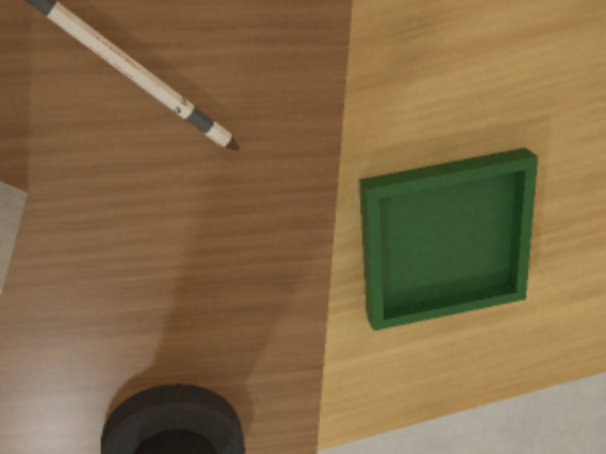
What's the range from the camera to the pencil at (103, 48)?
12.4 in.

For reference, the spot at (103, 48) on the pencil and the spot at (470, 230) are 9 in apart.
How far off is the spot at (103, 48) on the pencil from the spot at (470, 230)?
9 in.

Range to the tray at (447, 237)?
16.4 in.

